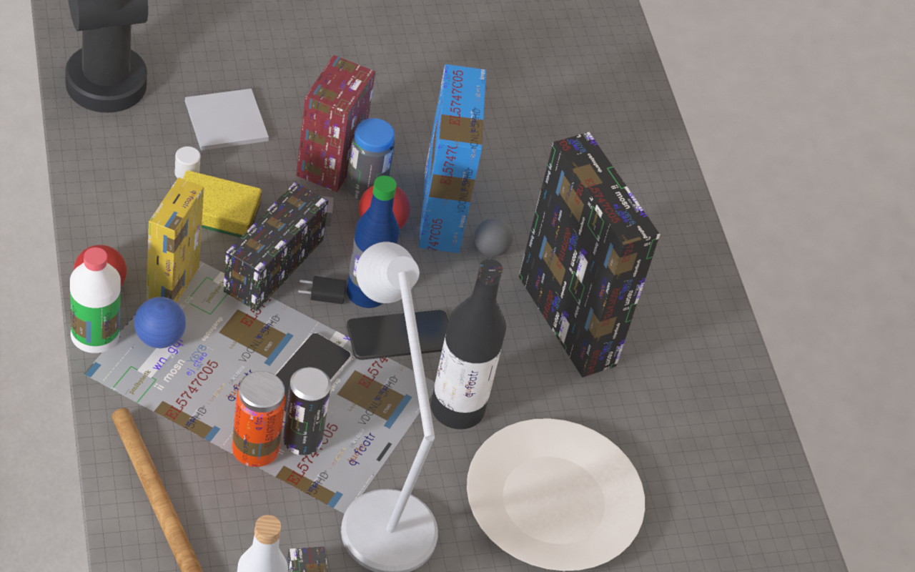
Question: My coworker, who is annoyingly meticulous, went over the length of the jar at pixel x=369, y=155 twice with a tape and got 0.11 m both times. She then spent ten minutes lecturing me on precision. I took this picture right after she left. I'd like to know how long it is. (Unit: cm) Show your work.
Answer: Physical span ~ 11.0 cm (as stated)
So the length is 11.0 cm.
